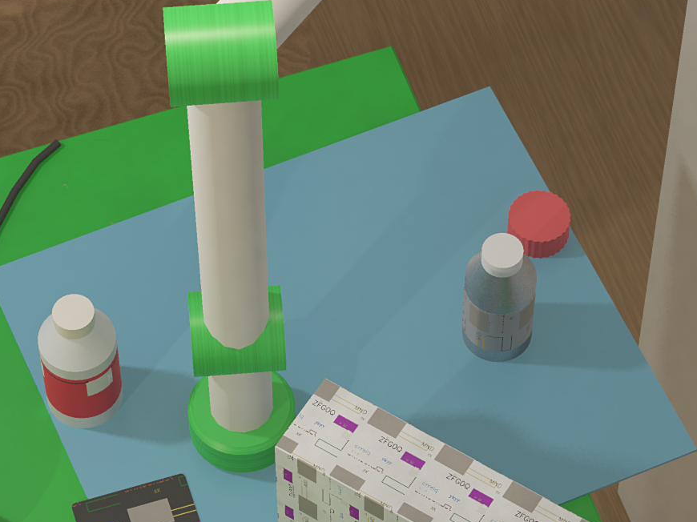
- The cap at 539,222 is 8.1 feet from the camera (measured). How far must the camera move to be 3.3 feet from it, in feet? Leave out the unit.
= 4.8
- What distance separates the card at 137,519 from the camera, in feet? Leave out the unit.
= 7.7
